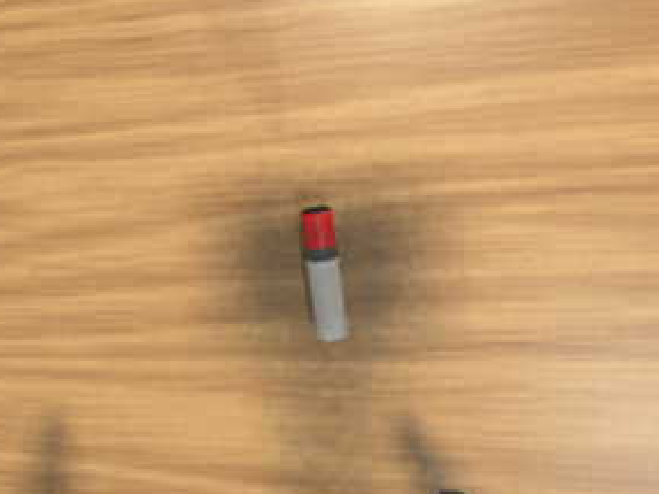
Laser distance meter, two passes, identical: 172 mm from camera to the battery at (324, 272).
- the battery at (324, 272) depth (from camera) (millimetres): 172
